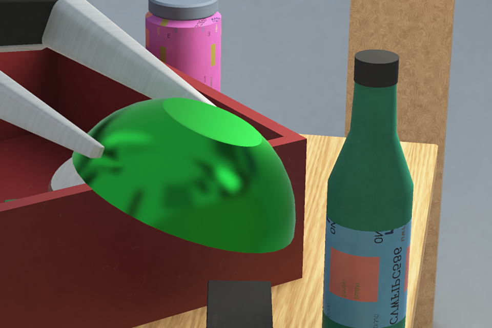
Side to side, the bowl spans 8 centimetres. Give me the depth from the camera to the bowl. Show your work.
Physical size = 8.0 cm, as given
Edge pixels: (88, 132), (294, 207)
Size in pixels = sqrt((294 - 88)^2 + (207 - 132)^2) = 219 px
Focal length: about 1630 px
Depth = focal length * physical size / size in pixels = 1630 * 8.0 / 219 = 59.5 cm
